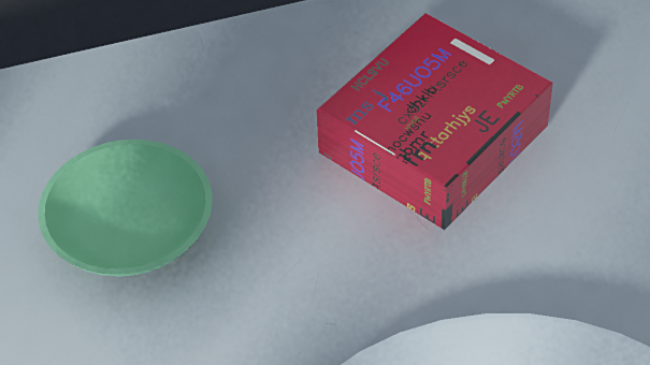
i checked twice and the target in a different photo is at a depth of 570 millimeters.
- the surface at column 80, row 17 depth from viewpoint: 891 millimeters
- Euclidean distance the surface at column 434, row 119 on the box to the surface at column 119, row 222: 149 millimeters
